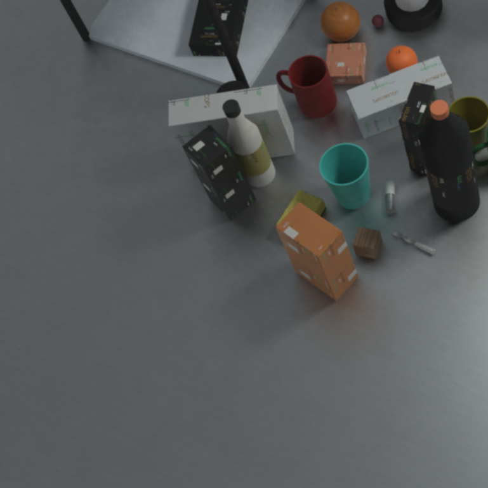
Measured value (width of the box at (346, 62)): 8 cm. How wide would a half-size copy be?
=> 4 cm
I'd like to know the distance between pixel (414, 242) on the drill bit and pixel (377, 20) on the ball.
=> 54 cm
